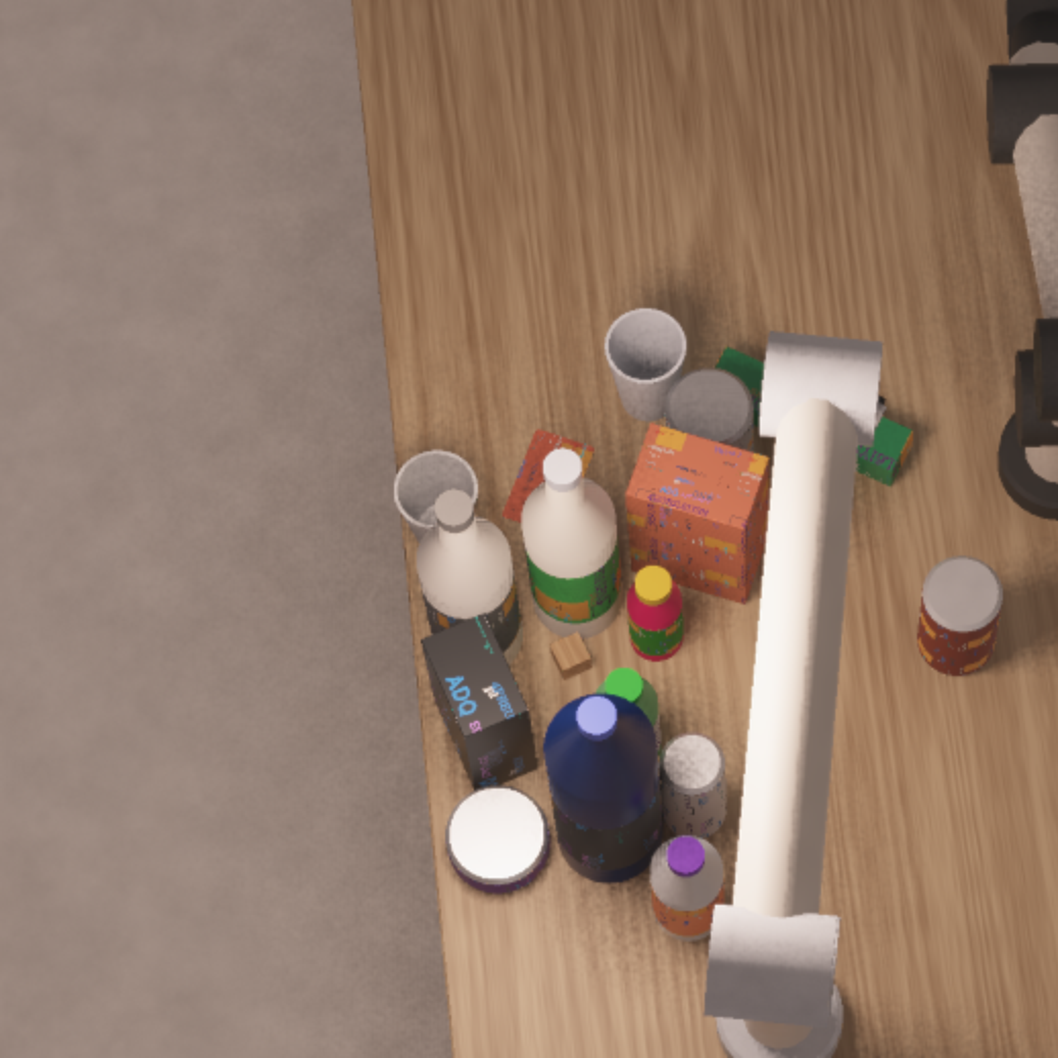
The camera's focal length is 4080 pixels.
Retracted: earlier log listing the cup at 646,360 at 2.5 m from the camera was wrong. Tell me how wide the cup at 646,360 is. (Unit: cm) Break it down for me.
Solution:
Depth ≈ 349.5 cm
Opposite edges: (609, 364), (681, 364)
Span in the image = 681 − 609 = 72 px
True span = depth × span in the image / focal length = 349.5 × 72 / 4080 = 6.2 cm
